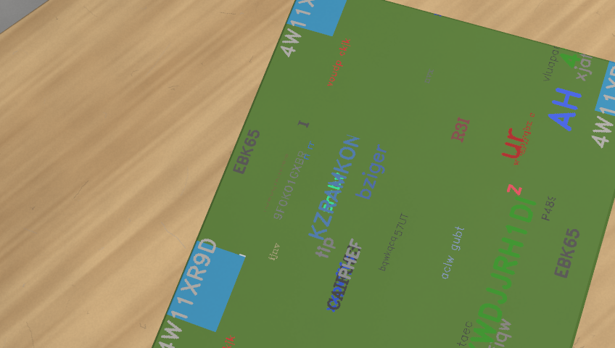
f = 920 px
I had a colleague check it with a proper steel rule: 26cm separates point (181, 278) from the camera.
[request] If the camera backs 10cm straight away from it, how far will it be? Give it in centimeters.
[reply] 36cm
